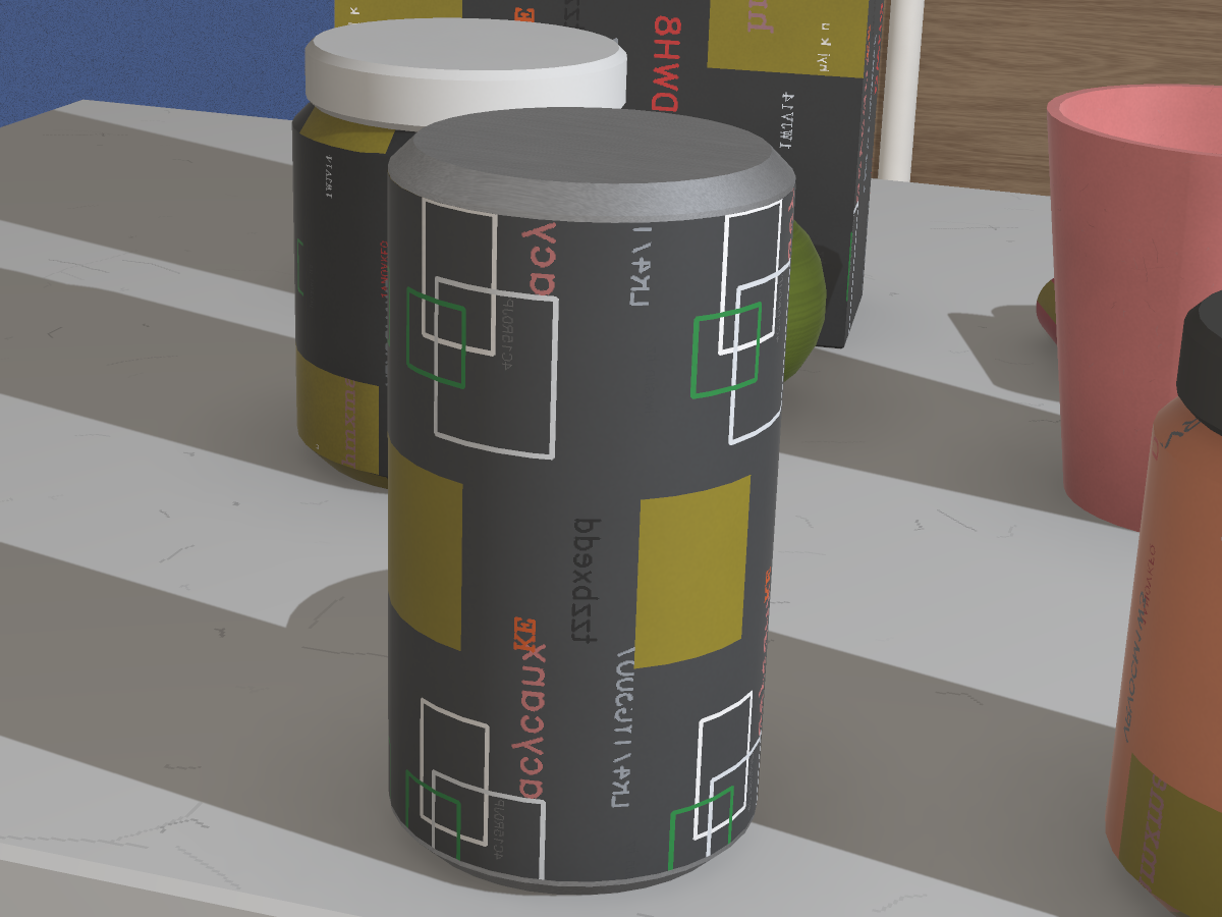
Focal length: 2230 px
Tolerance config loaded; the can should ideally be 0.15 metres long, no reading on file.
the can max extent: 0.13 metres
